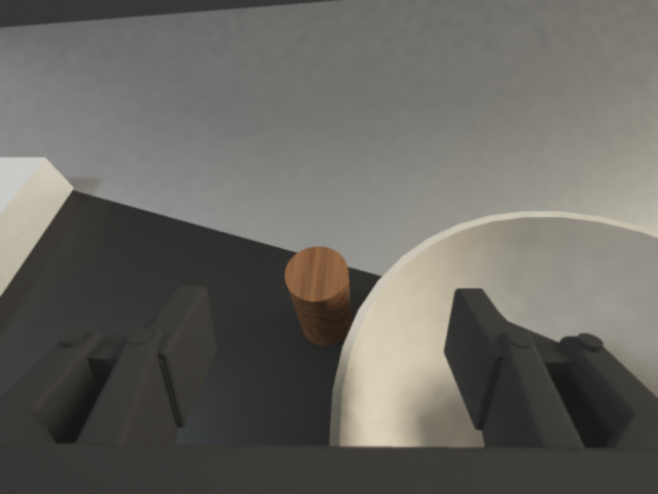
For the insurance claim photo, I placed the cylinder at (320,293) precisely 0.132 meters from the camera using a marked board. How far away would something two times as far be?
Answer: 0.264 meters
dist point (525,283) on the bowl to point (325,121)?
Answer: ~0.184 meters
